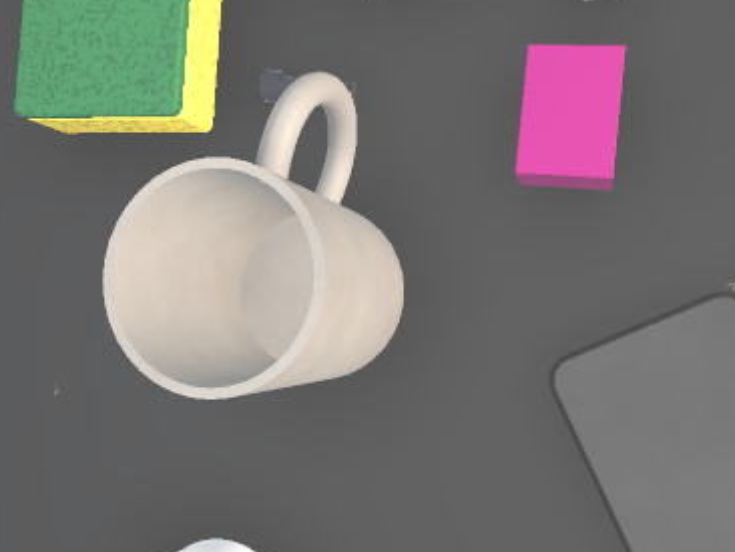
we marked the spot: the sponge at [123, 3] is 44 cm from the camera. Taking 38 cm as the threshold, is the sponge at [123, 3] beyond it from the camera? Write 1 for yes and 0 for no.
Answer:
1
